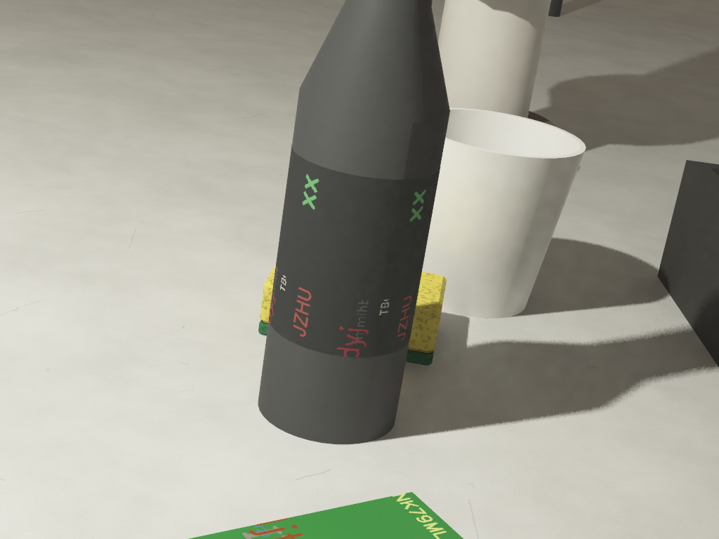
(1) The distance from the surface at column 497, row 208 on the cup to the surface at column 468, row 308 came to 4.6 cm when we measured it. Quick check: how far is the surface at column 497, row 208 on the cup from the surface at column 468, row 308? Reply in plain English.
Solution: I get 4.6 cm.
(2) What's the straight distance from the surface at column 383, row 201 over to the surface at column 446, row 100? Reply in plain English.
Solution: 3.6 cm
